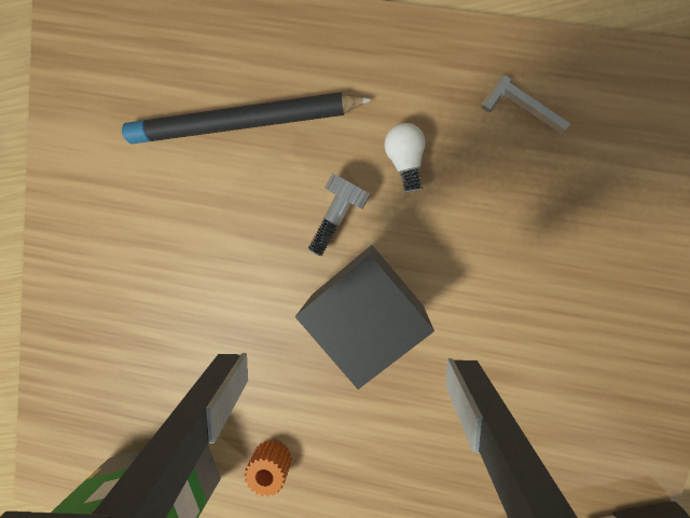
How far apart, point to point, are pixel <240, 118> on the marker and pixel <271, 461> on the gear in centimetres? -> 19.9
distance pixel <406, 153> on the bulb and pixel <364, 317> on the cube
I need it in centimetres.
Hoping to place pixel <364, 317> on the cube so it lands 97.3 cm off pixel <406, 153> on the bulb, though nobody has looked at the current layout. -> 8.6
